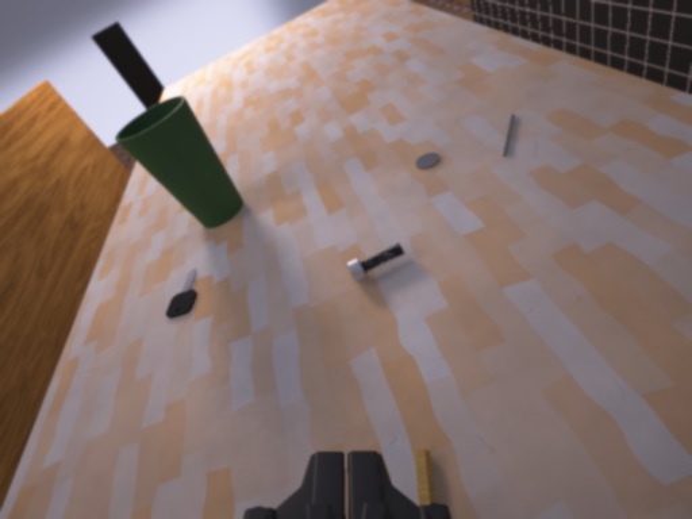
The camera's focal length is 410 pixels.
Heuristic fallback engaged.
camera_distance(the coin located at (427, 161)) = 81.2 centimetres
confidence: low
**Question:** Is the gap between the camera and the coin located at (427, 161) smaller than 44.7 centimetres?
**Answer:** Yes.

